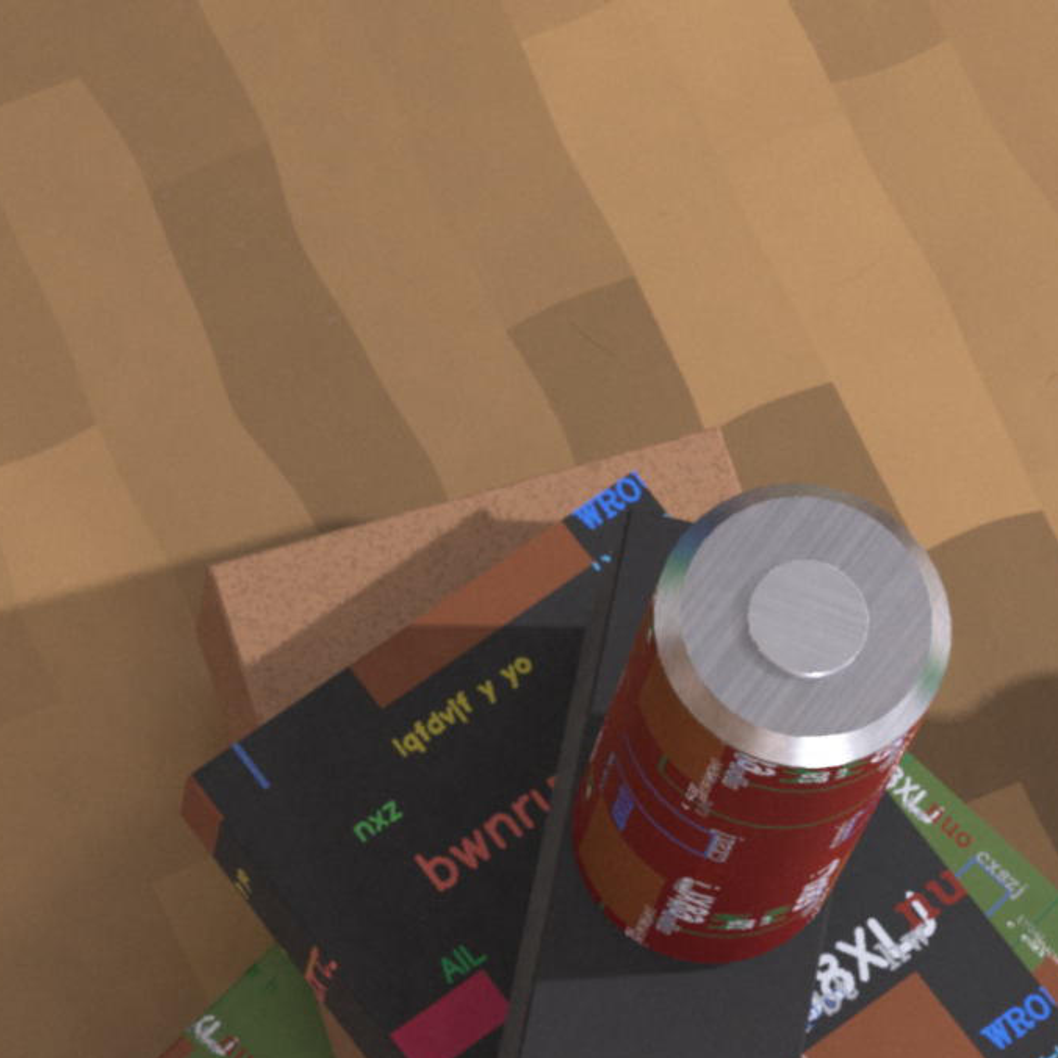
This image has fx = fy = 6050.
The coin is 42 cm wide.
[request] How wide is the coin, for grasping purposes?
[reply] It looks closer to 2.1 cm, so I'd double-check that 42 cm.
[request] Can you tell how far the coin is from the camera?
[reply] 106.1 cm
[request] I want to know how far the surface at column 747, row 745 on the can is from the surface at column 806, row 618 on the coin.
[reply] 2.5 cm
